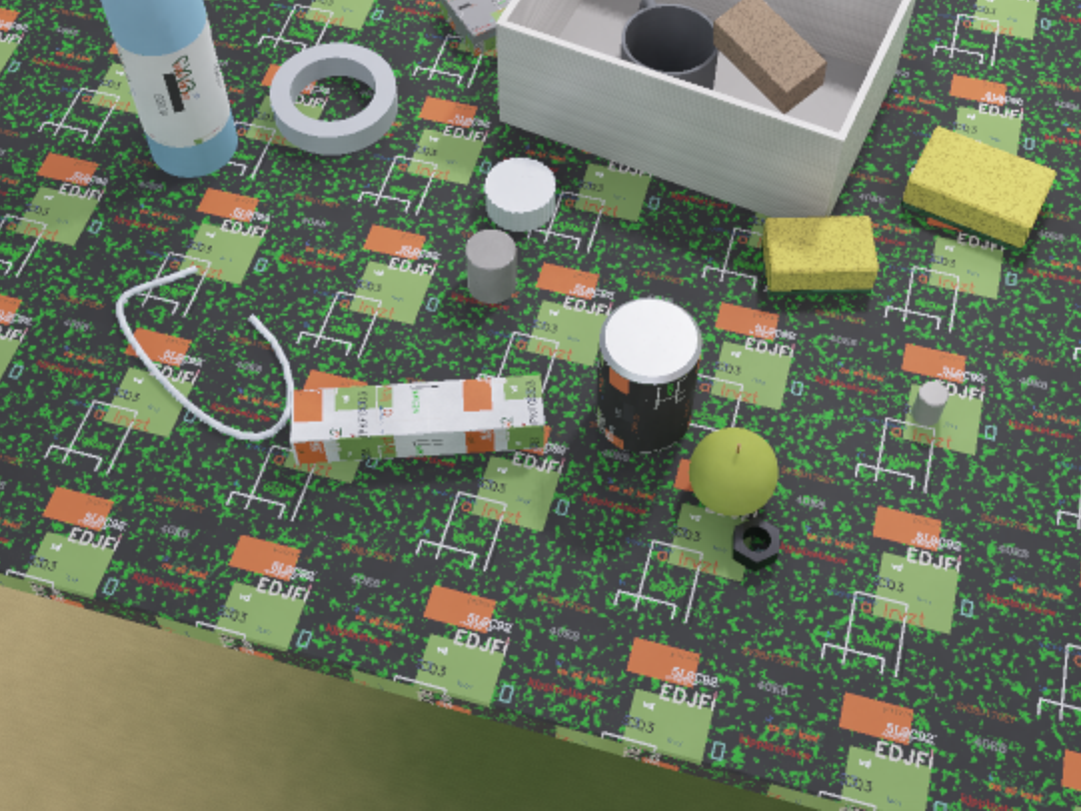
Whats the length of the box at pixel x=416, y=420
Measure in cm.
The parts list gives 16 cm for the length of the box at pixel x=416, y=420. 16
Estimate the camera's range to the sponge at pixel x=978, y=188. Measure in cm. 107.1
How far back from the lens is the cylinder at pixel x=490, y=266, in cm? 102.7
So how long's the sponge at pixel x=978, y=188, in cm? 8.8
